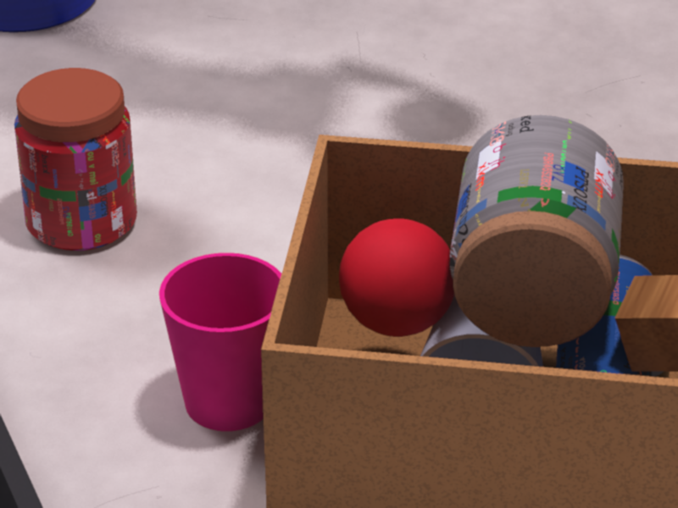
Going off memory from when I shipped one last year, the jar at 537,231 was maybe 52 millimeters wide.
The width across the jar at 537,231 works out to 88 millimeters.
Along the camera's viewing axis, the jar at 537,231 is 1074 millimeters out.
